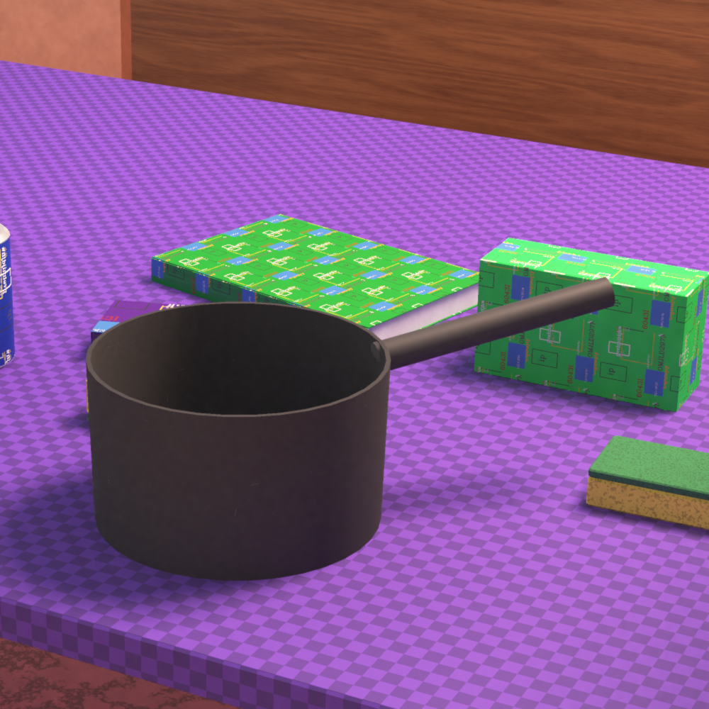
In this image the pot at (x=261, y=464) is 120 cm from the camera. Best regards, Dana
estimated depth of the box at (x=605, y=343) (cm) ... 150
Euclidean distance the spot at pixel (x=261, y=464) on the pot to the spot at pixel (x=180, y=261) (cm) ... 54
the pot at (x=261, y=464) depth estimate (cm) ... 120
